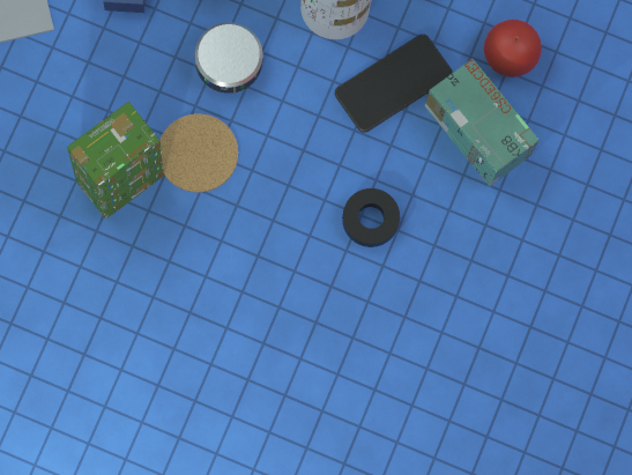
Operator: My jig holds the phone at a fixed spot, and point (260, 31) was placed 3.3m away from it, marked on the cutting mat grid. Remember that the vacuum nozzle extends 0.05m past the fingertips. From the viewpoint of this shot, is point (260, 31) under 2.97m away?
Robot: no
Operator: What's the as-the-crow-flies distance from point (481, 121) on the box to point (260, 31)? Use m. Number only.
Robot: 0.37
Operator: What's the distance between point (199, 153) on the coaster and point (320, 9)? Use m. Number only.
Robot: 0.28
